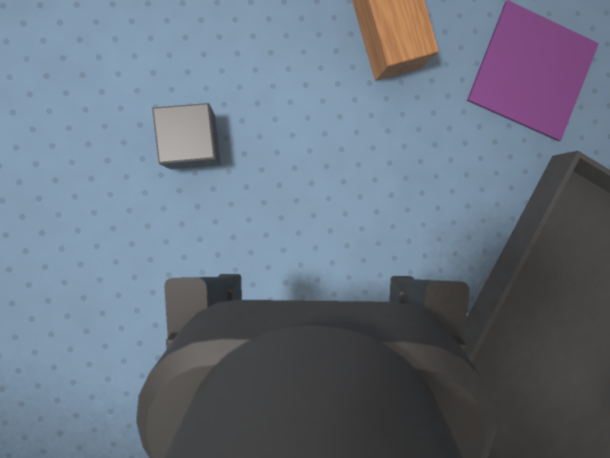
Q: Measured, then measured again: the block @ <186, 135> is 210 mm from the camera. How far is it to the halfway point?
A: It works out to 105 mm.
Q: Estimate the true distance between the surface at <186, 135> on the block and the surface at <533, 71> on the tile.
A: I get 207 mm.
